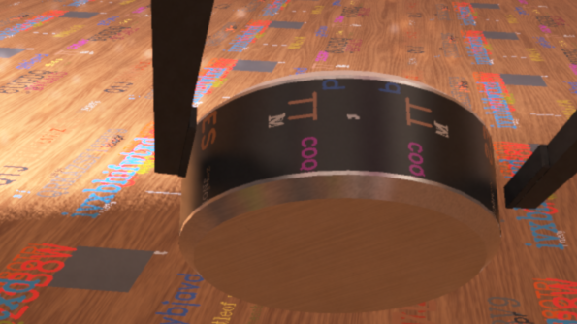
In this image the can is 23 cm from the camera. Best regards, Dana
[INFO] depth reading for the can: 23 cm
